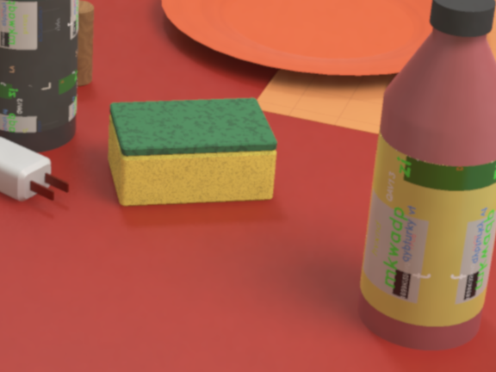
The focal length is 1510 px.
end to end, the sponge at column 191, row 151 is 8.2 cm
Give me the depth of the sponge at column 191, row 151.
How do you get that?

Physical size = 8.2 cm (given)
Endpoints: (108, 154), (274, 149)
Size in the image = √((274 - 108)² + (154 - 149)²) = 166 px
Distance from the camera = focal length × physical size / size in the image = 1510 × 8.2 / 166 = 74.6 cm
